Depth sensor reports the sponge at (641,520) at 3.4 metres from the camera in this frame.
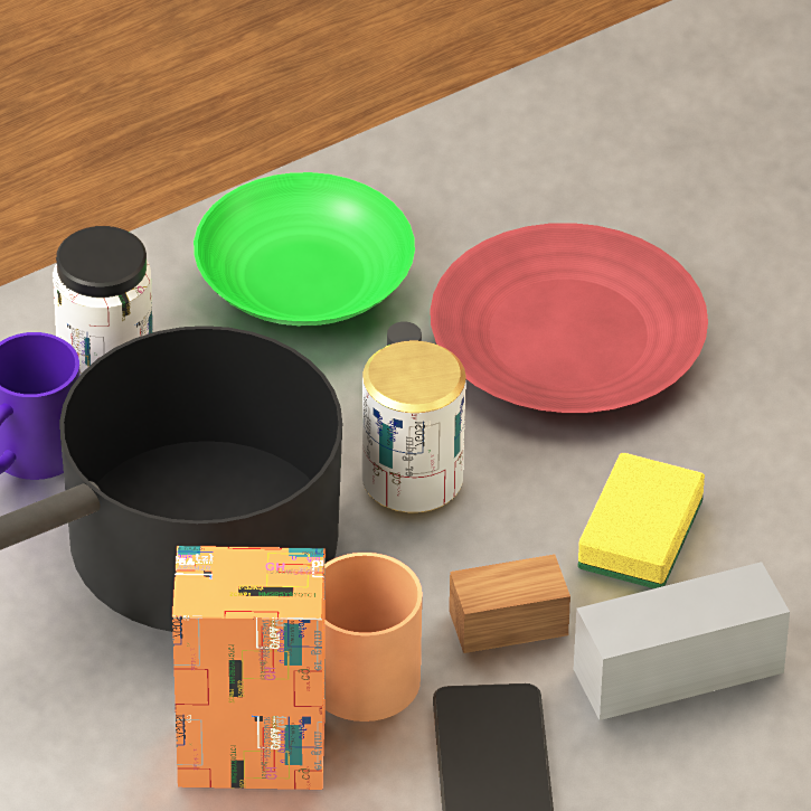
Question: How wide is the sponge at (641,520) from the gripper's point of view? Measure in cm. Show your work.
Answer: Distance = 340.0 cm, as given
Endpoints: (598, 501), (683, 540)
Apparent size = sqrt((683 - 598)^2 + (540 - 501)^2) = 94 px
Focal length: about 4800 px
True size = distance * apparent size / focal length = 340.0 * 94 / 4800 = 6.7 cm
